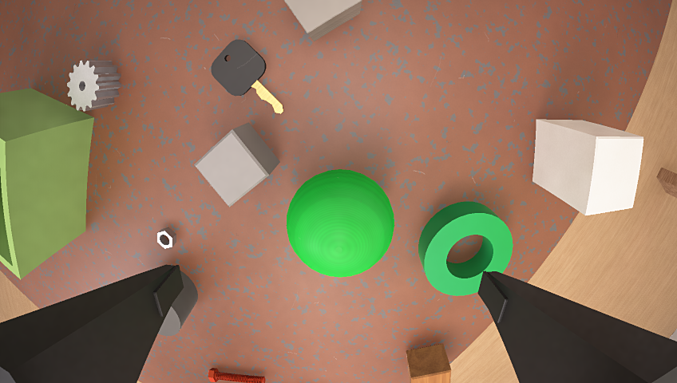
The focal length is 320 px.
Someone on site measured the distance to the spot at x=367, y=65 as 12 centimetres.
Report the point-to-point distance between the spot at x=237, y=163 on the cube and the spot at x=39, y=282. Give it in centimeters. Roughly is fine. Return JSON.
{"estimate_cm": 24}
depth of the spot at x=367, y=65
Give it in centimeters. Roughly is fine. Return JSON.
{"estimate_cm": 12}
